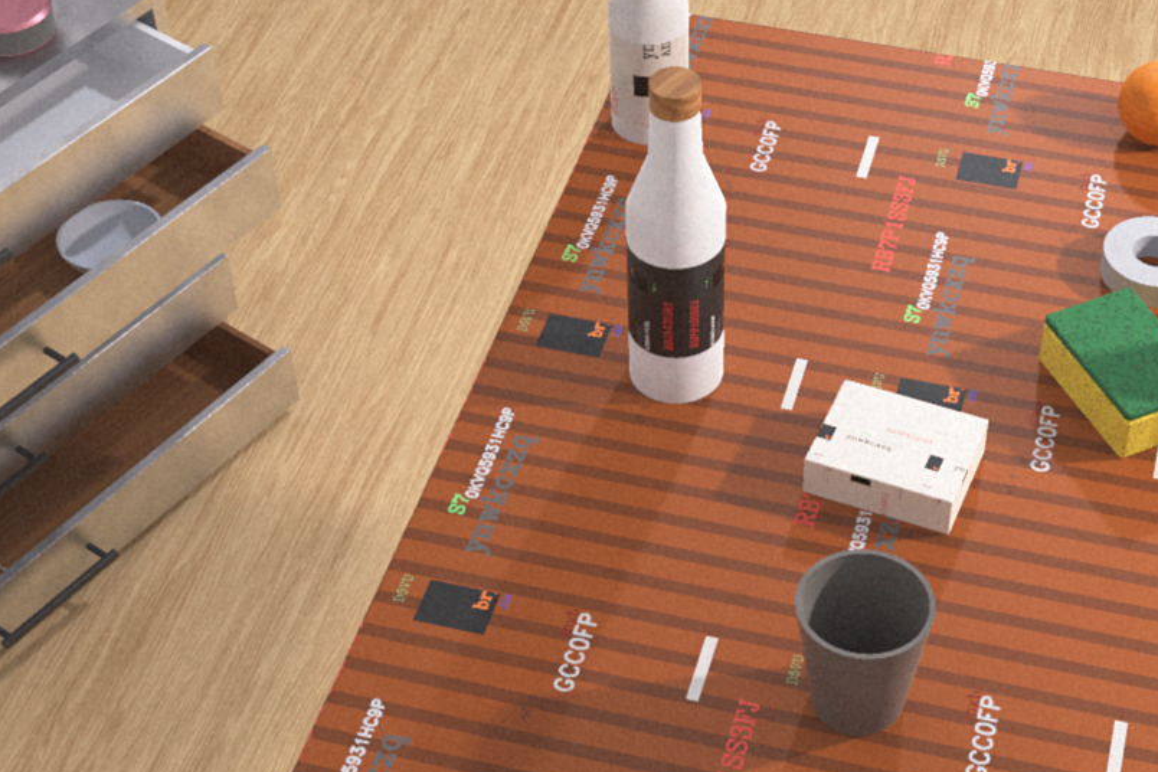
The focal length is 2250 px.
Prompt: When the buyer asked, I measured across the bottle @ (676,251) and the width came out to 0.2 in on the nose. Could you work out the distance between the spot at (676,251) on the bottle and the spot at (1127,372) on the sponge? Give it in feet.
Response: about 1 foot

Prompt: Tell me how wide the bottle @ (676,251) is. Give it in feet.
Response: Roughly 0.2 feet. The 0.2 in figure must have the wrong number or unit.

